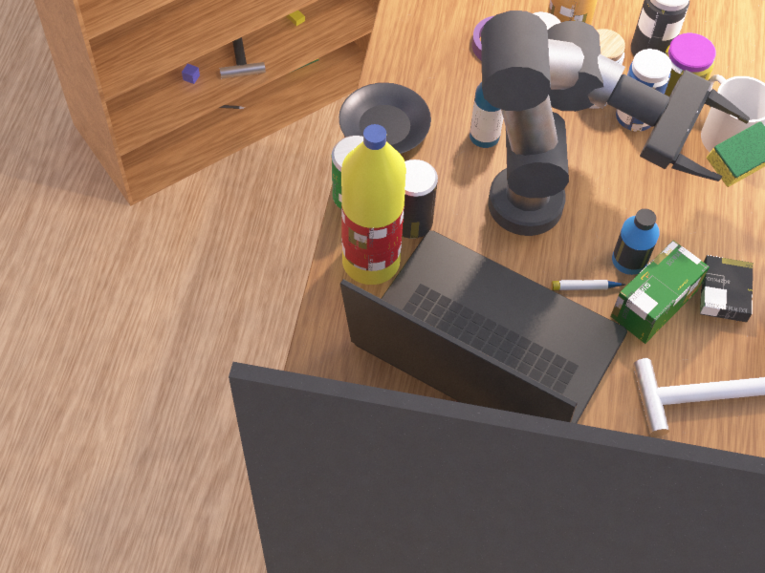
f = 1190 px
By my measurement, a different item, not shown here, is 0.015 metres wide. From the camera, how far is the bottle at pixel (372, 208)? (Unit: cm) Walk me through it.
Real span ≈ 8.6 cm
Edges: (341, 204), (404, 204)
Apparent span = 404 − 341 = 63 px
Distance = focal length × real span / apparent span = 1190 × 8.6 / 63 = 162.4 cm
